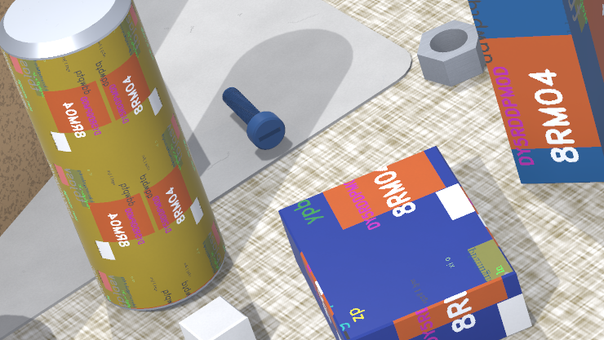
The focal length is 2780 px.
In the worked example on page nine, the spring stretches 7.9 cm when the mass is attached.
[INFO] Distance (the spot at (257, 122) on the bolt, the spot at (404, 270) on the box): 14.7 cm
